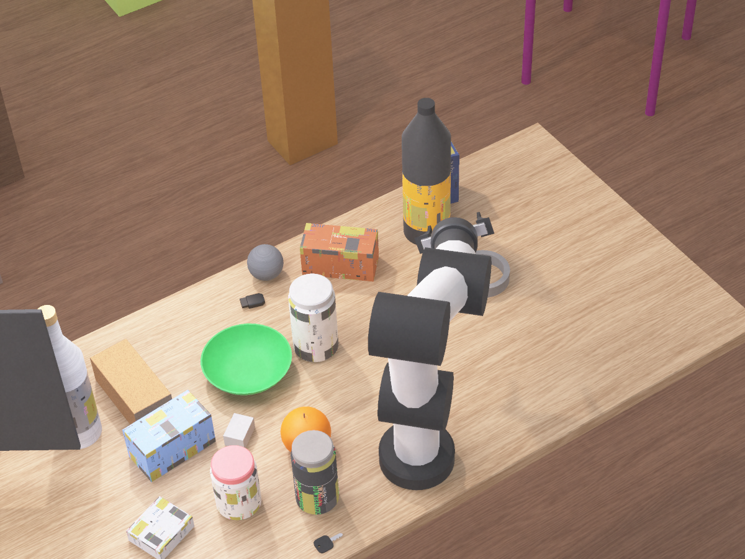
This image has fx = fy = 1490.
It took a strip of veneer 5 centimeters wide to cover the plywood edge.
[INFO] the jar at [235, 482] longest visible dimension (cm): 12
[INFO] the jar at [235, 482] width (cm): 7
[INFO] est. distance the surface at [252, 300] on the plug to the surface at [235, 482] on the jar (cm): 47
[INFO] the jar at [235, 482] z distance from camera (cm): 231
